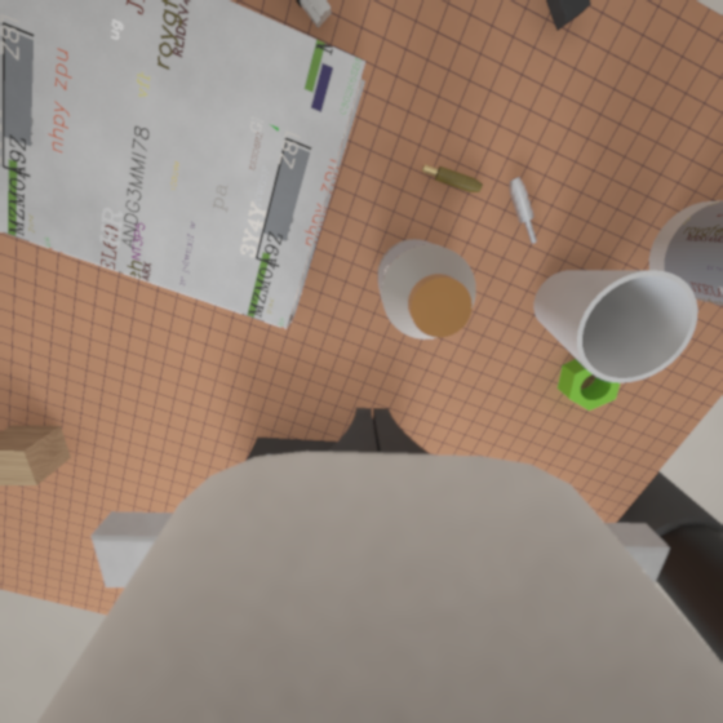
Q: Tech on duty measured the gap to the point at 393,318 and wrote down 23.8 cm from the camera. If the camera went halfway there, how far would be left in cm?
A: 11.9 cm.
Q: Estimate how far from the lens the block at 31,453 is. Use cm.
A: 34.4 cm.
